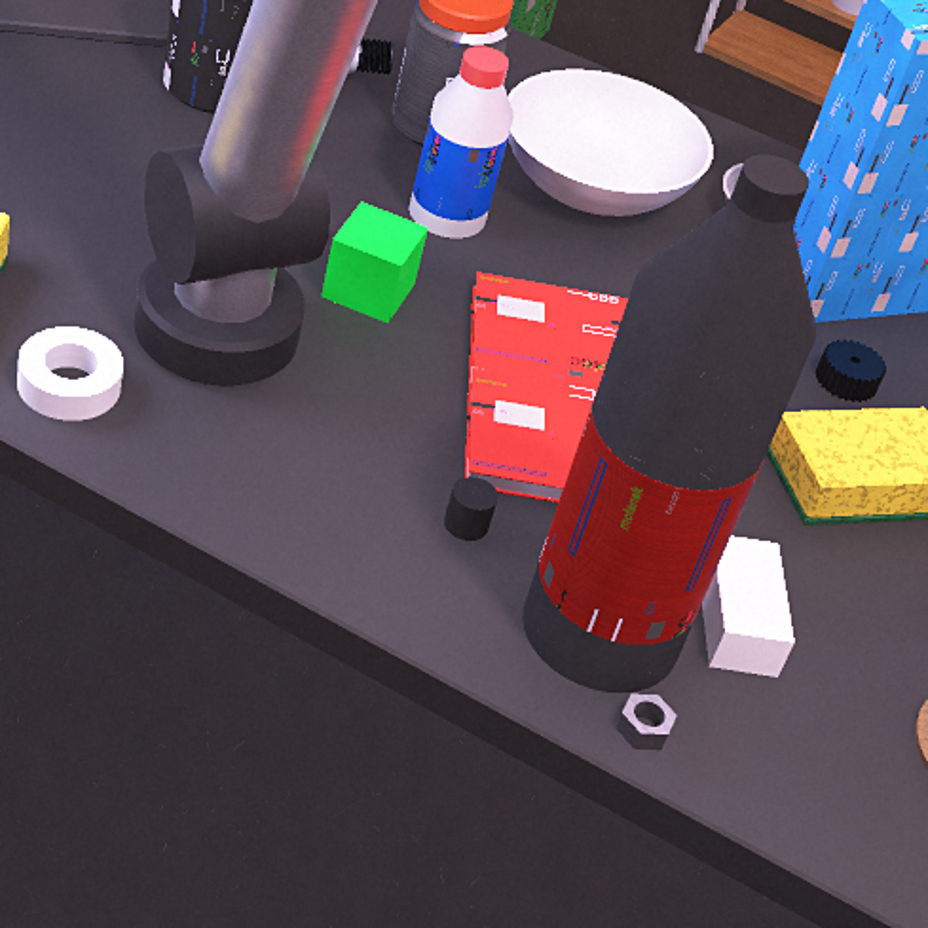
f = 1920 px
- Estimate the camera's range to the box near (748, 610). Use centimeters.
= 104.3
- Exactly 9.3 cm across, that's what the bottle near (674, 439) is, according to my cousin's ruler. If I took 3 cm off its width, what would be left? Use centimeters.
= 6.3
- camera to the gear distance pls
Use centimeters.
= 132.9
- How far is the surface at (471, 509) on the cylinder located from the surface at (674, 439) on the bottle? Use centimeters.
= 21
